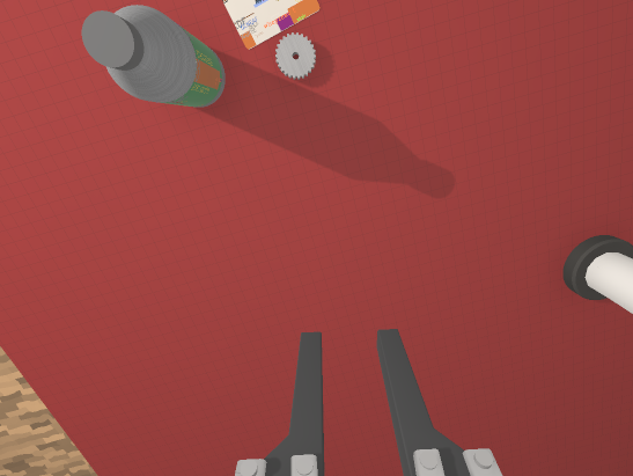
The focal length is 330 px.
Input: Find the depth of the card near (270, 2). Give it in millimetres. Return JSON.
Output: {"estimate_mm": 344}
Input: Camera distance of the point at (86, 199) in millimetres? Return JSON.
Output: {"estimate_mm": 406}
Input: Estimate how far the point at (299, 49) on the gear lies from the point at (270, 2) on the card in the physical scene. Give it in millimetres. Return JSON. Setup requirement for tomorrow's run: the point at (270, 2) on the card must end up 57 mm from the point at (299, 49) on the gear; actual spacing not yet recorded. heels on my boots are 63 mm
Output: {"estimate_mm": 53}
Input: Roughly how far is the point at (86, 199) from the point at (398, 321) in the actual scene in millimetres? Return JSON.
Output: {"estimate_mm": 427}
